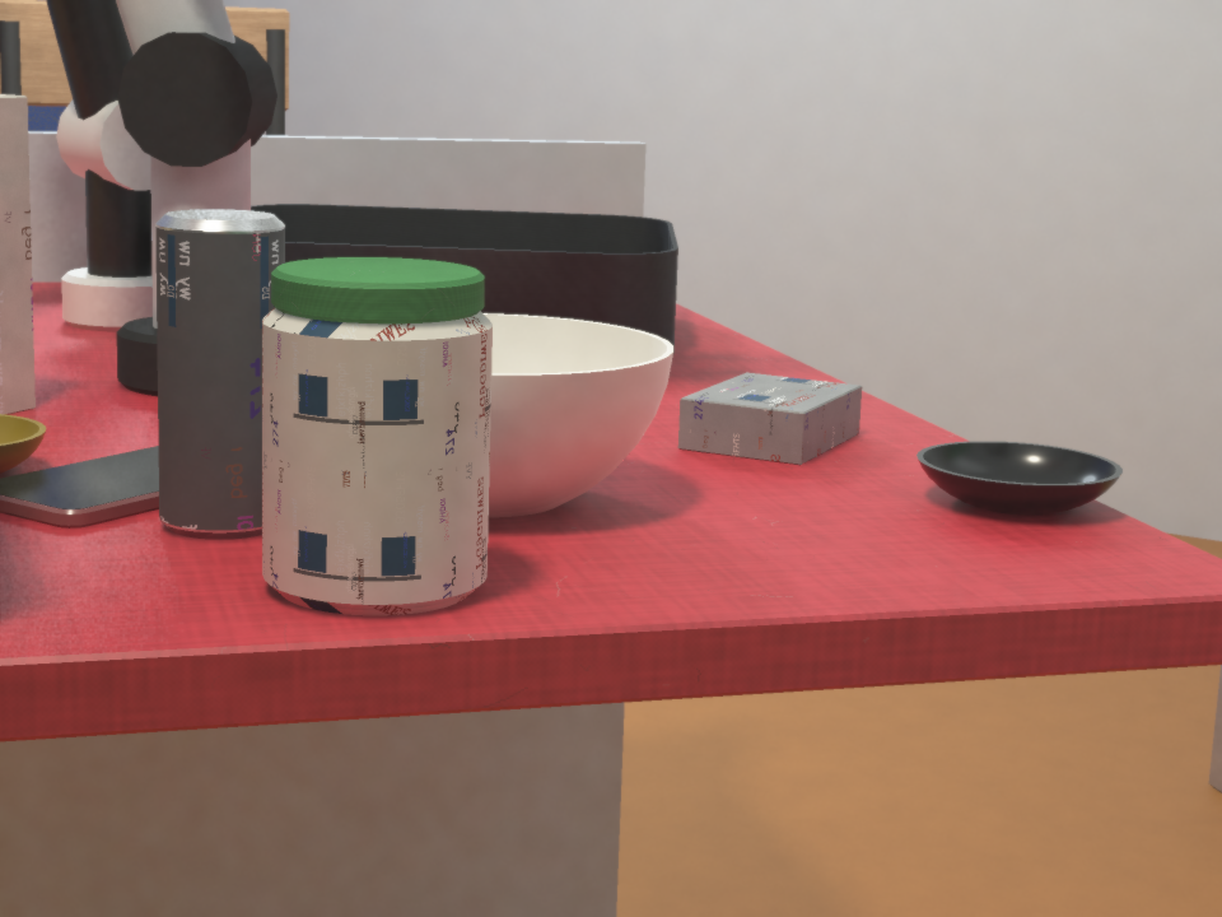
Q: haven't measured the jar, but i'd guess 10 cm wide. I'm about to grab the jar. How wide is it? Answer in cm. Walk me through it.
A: Distance from the camera ≈ 76.1 cm
Edges: (262, 436), (489, 436)
Size in the image = 489 - 262 = 227 px
Focal length ≈ 2030 px
Real size = distance from the camera · size in the image / focal length = 76.1 · 227 / 2030 = 8.5 cm
